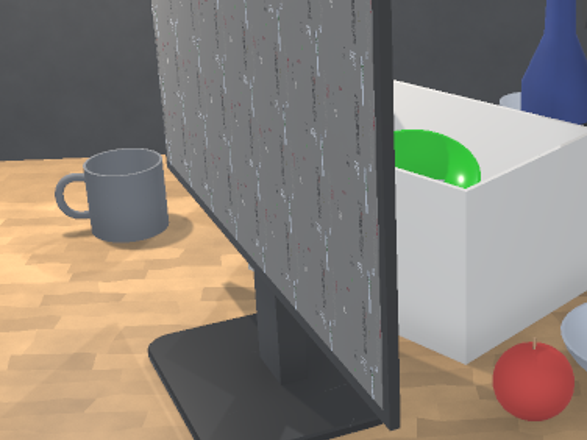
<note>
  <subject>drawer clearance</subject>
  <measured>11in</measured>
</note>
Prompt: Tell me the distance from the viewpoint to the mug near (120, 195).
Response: 51.9in

